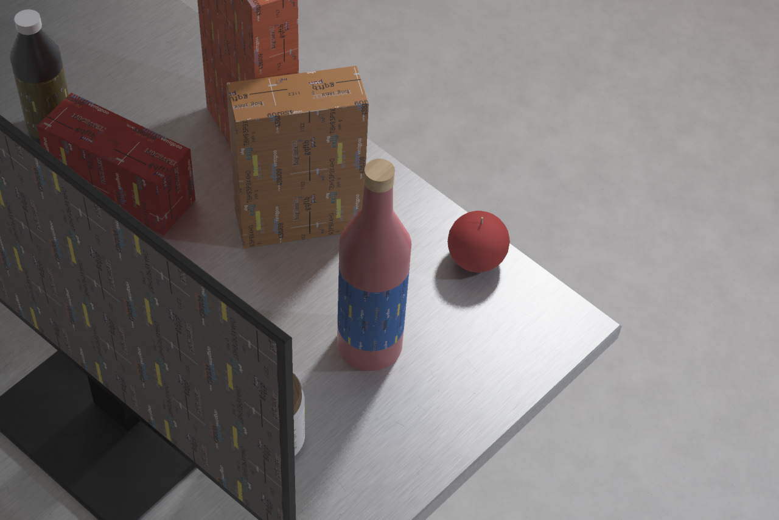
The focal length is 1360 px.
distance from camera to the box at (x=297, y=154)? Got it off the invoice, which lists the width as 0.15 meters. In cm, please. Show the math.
Real size ≈ 15.0 cm (as stated)
Edge pixels: (232, 165), (366, 148)
Apparent size = √((366 − 232)² + (165 − 148)²) = 135 px
Depth = focal length × real size ÷ apparent size = 1360 × 15.0 ÷ 135 = 151.1 cm
